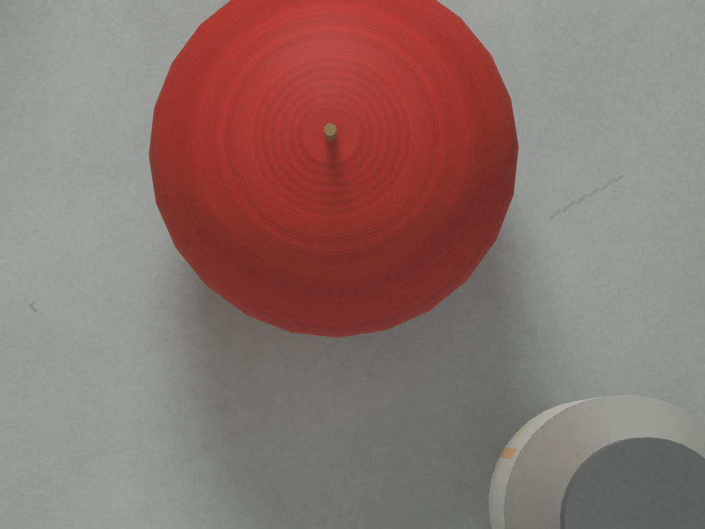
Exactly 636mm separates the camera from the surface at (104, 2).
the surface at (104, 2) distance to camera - 636mm
